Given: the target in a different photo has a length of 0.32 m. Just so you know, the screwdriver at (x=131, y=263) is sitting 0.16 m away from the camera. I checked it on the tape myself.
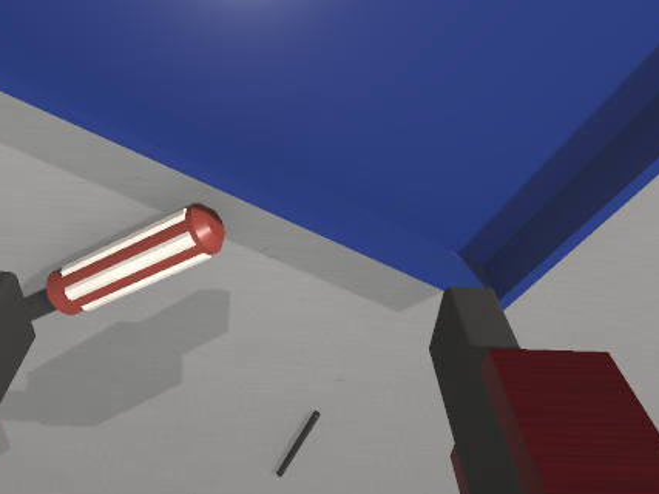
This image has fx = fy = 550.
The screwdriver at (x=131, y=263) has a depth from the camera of 0.16 m.
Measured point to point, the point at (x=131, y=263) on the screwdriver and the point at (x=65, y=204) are 0.03 m apart.
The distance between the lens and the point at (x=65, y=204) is 0.166 m.
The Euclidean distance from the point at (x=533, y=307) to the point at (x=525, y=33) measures 0.1 m.
